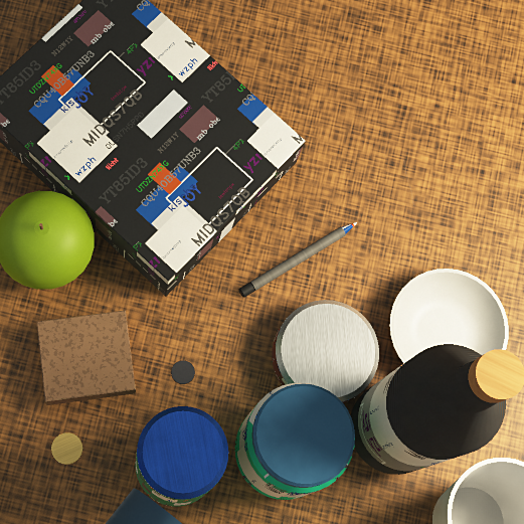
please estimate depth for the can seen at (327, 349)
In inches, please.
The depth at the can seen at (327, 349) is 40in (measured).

40in

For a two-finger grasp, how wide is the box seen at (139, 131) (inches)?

8.8in

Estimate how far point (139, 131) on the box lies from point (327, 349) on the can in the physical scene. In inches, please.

9.3in

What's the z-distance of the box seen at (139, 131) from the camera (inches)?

40.4in

